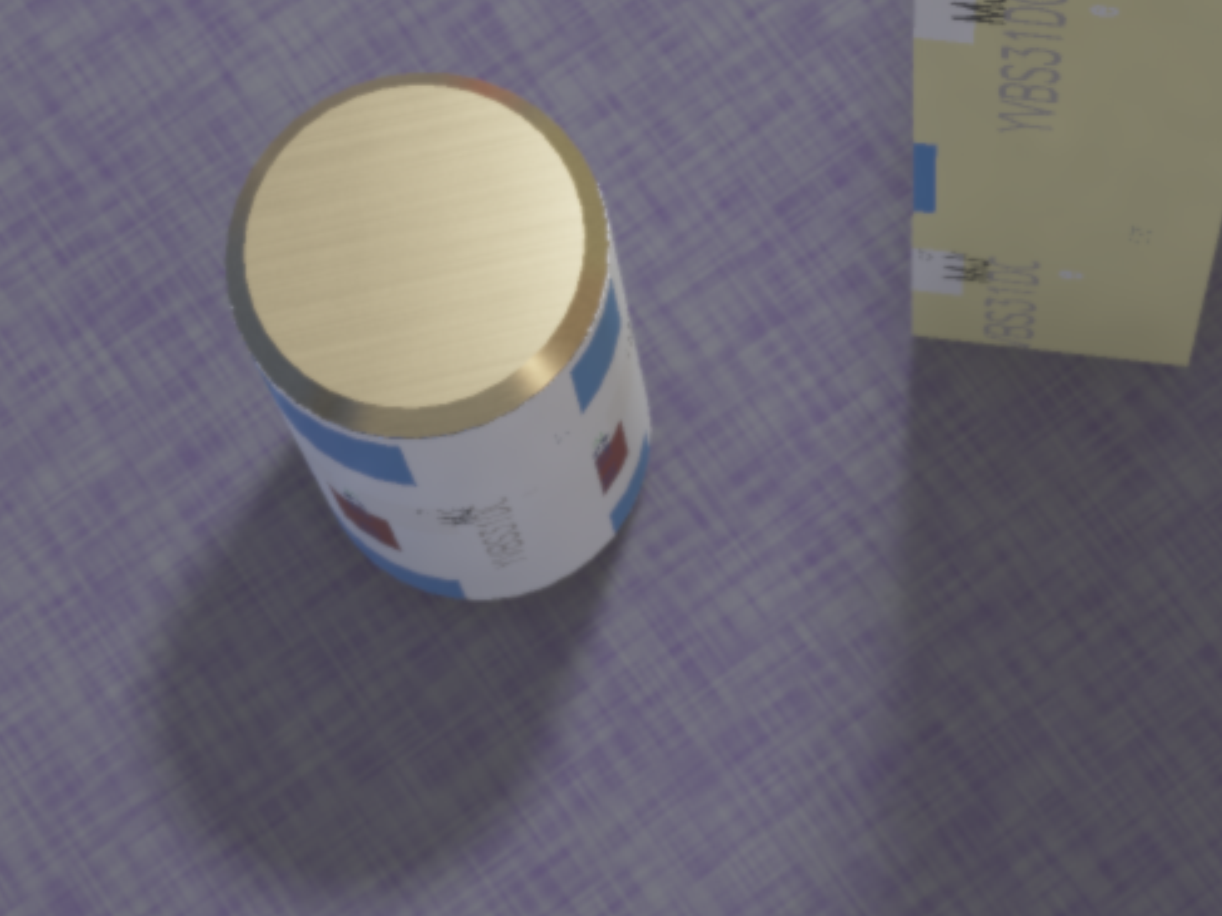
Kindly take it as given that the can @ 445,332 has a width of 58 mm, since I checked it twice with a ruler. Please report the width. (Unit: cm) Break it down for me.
Physical size ~ 5.8 cm (as stated)
So the width is 5.8 cm.
